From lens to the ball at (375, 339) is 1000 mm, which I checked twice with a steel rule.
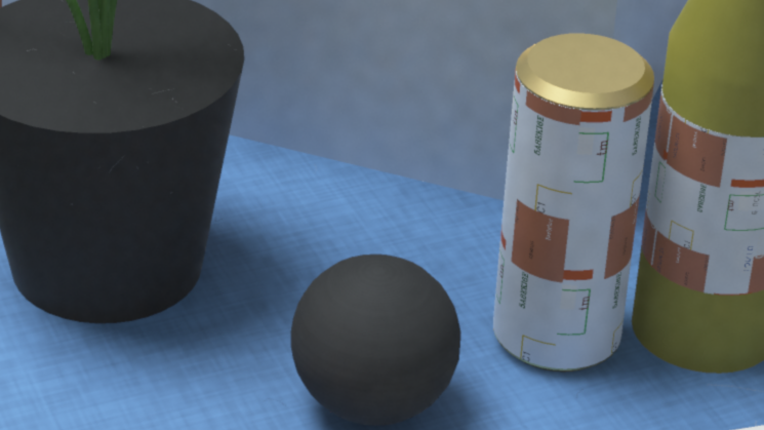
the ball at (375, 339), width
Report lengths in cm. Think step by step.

Depth ~ 100.0 cm (given)
Edge pixels: (292, 333), (459, 345)
Apparent size = sqrt((459 - 292)**2 + (345 - 333)**2) = 167 px
Focal length ~ 2100 px
Real size = depth * apparent size / focal length = 100.0 * 167 / 2100 = 8.0 cm
